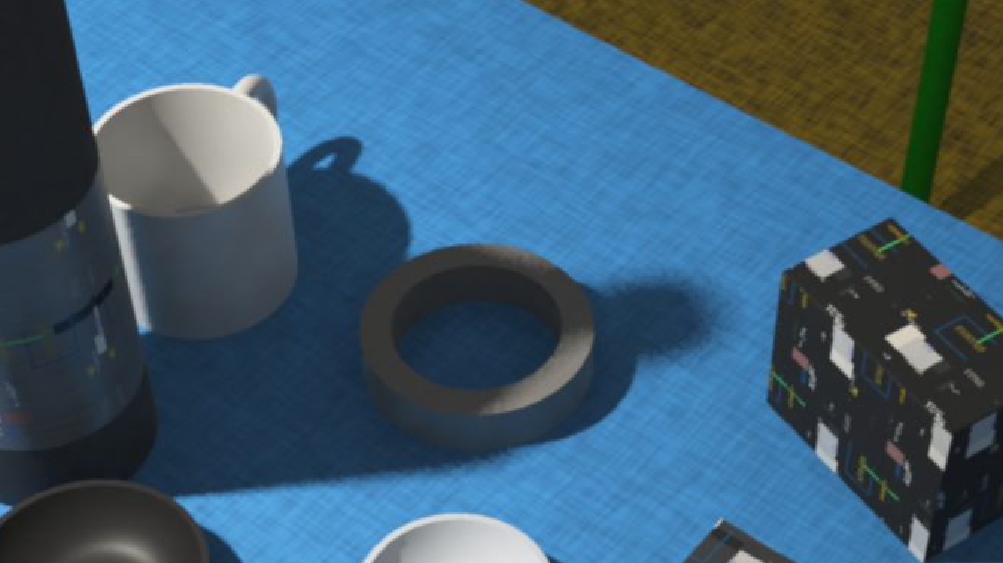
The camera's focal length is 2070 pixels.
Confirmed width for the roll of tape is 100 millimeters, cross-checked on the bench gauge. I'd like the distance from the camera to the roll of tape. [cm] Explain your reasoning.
Physical size = 10.0 cm (as stated)
Endpoints: (361, 347), (592, 347)
Apparent size = 592 - 361 = 231 px
Distance = focal length * physical size / apparent size = 2070 * 10.0 / 231 = 89.6 cm
